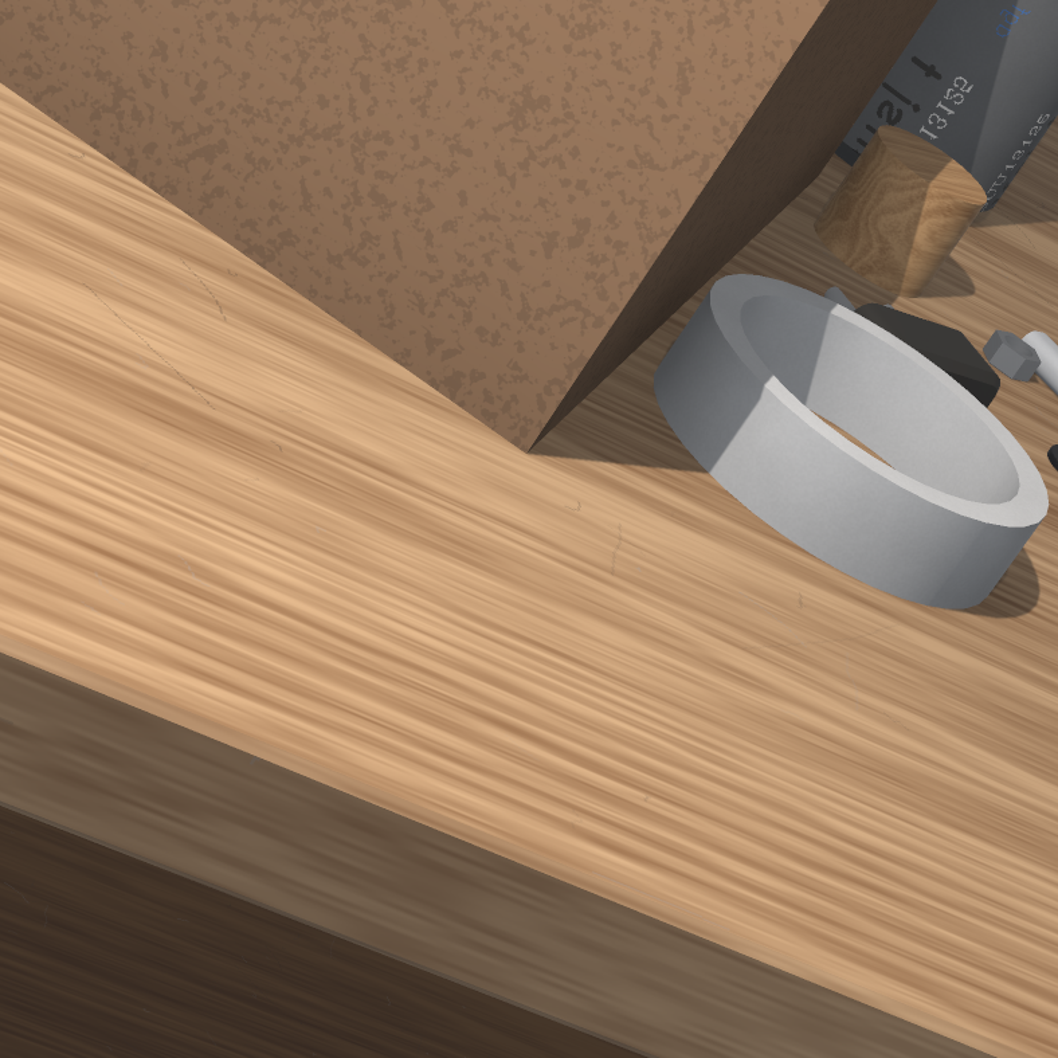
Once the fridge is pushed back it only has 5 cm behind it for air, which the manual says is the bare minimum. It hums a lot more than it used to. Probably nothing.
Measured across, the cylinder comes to 3.4 cm.
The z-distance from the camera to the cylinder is 113.4 cm.
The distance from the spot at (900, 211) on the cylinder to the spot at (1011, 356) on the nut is 4.8 cm.
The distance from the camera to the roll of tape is 94.9 cm.
